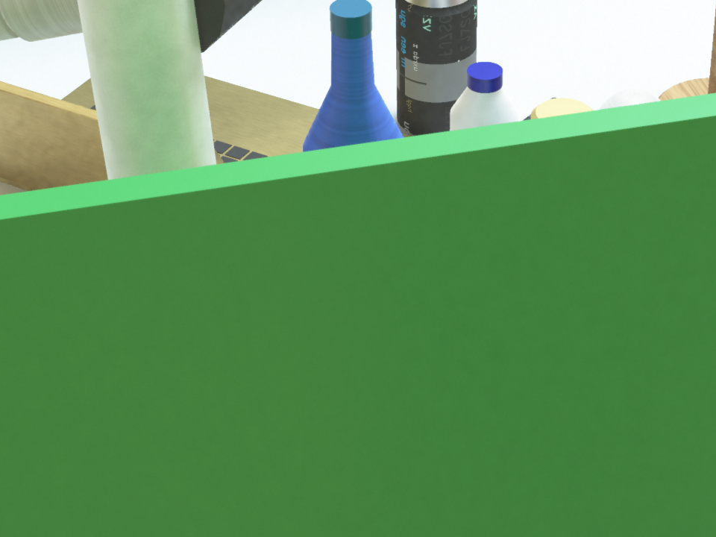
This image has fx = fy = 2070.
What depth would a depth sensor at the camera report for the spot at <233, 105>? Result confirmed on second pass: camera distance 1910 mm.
1910 mm
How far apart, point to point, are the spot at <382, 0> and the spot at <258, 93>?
232 mm
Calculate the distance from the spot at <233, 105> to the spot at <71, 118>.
340 mm
